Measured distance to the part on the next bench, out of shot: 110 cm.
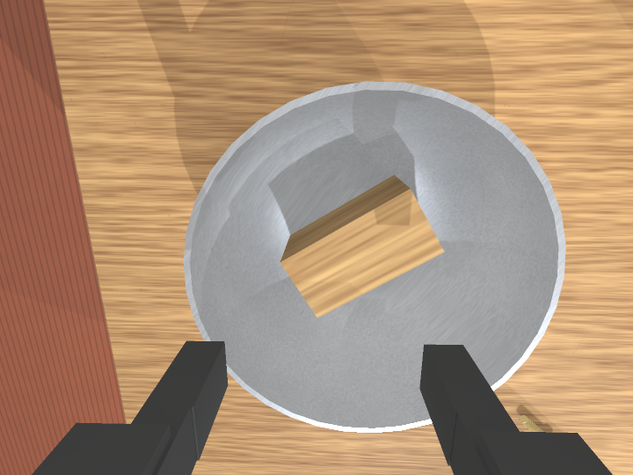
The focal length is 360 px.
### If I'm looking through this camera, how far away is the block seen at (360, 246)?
Its depth is about 16.9 cm.

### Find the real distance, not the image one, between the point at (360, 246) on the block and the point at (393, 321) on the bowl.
roughly 7.8 cm

